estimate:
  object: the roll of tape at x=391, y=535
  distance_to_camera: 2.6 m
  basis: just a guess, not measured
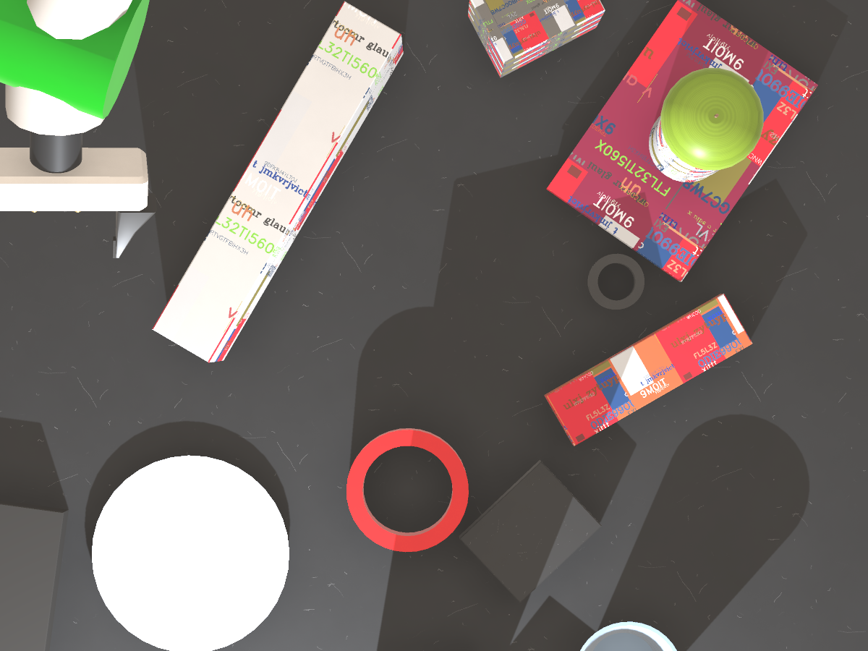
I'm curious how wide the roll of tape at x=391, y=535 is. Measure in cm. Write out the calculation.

Distance from the camera ≈ 289.0 cm
Edges: (346, 490), (468, 490)
Apparent size = 468 - 346 = 122 px
Focal length ≈ 3430 px
True size = distance from the camera * apparent size / focal length = 289.0 * 122 / 3430 = 10.3 cm
